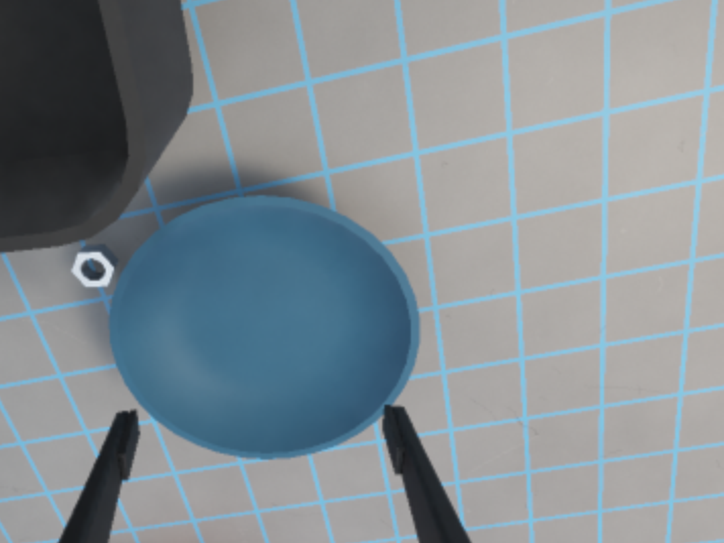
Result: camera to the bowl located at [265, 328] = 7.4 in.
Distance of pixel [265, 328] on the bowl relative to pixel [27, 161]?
I get 3.3 in.

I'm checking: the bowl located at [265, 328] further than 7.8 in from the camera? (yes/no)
No.

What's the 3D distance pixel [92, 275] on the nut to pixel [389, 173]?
3.7 in

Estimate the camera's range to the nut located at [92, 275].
The camera is 6.8 in from the nut located at [92, 275].

